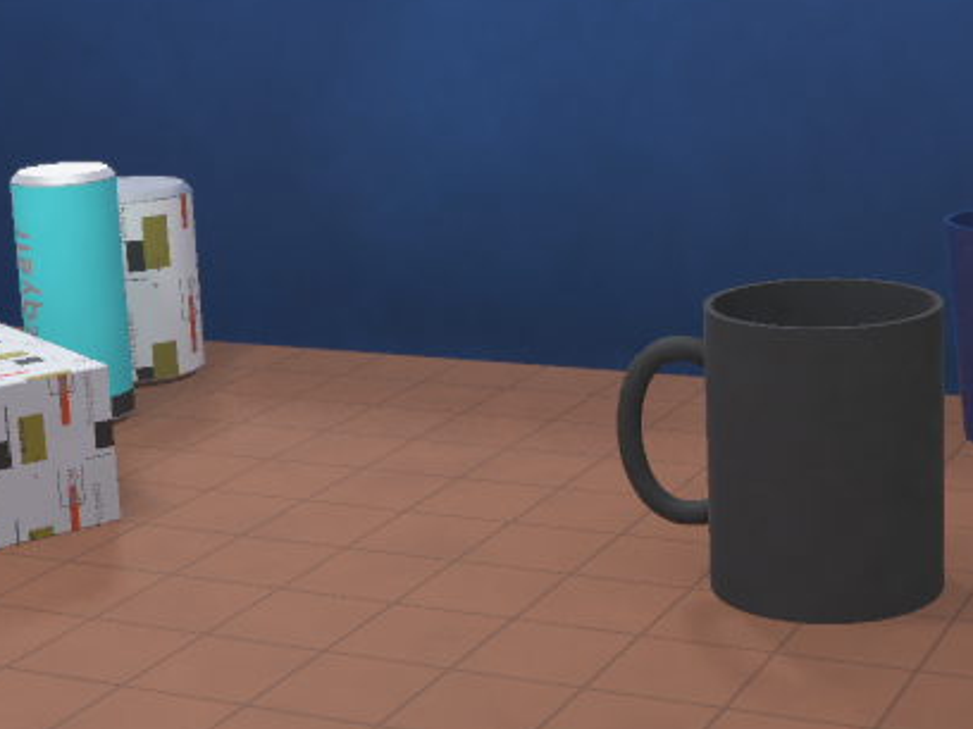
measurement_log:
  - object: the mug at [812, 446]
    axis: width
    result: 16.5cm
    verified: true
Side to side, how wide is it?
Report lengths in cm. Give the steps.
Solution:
Real span = 16.5 cm (given)
So the width is 16.5 cm.
